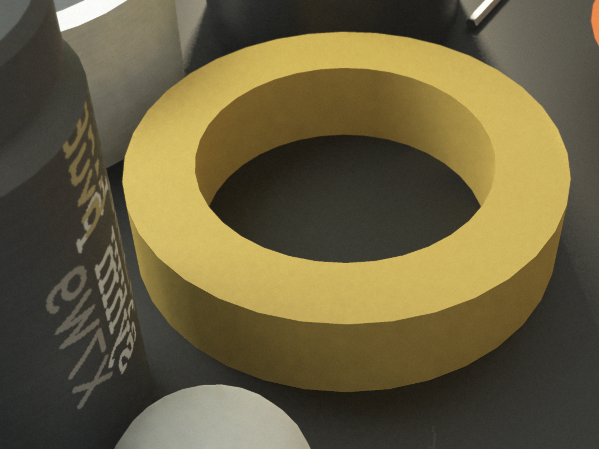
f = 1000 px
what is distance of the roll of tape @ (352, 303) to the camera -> around 0.218 metres
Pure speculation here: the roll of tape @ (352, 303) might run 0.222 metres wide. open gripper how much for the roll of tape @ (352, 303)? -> around 0.105 metres
